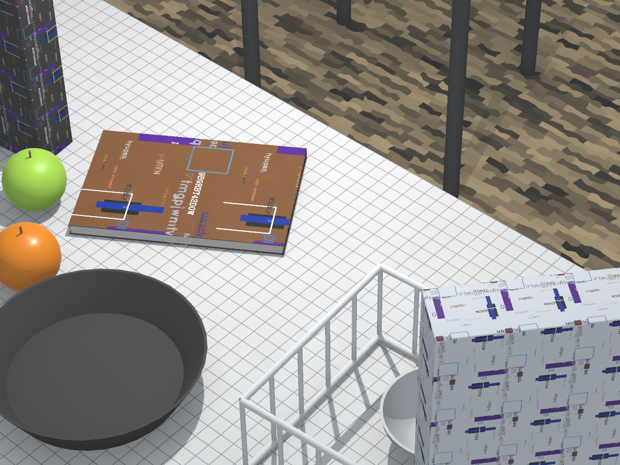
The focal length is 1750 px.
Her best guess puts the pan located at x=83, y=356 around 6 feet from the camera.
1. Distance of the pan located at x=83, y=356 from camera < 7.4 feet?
yes
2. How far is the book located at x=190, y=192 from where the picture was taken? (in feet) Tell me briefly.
In camera coordinates, the book located at x=190, y=192 has a depth of 6.6 feet.
